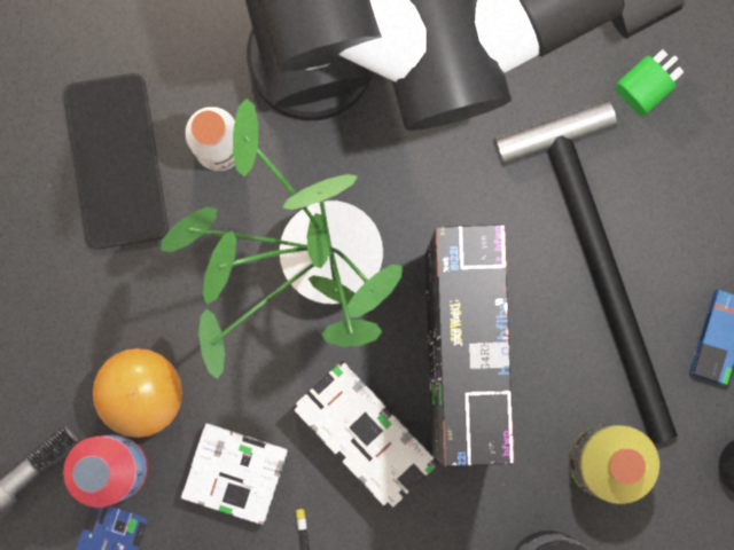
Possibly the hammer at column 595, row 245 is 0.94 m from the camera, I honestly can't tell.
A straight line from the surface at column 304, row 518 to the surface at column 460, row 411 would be 0.33 m long.
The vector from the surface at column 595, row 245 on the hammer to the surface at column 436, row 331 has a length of 0.26 m.
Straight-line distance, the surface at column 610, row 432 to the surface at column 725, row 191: 0.28 m.
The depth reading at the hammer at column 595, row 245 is 1.85 m.
